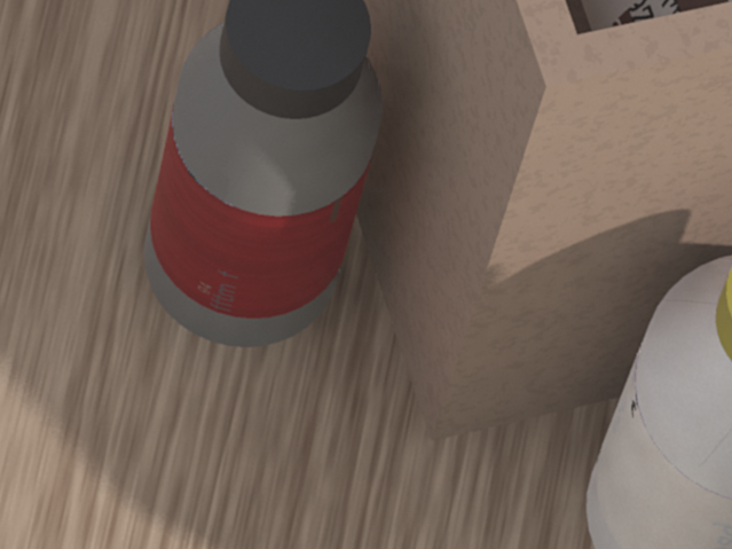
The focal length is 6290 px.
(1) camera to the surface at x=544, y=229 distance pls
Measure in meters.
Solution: about 1.28 m
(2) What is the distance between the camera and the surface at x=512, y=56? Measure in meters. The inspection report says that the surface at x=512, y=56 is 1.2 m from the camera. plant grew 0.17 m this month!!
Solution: 1.2 m
